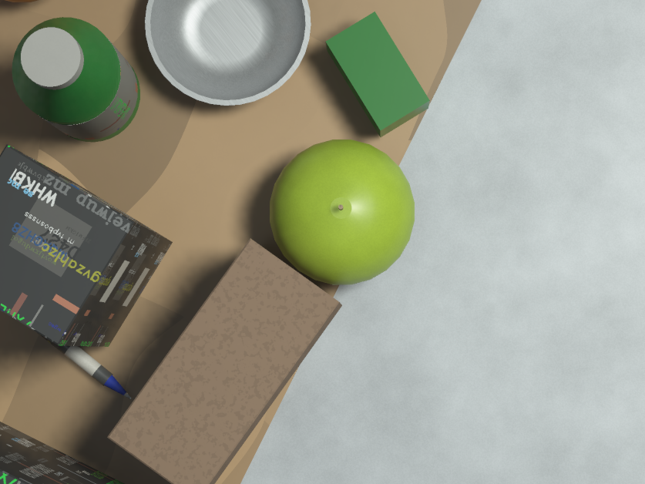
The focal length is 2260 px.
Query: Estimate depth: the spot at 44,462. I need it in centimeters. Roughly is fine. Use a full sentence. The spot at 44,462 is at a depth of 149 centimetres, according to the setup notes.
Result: The distance between the lens and the spot at 44,462 is 149 centimetres.
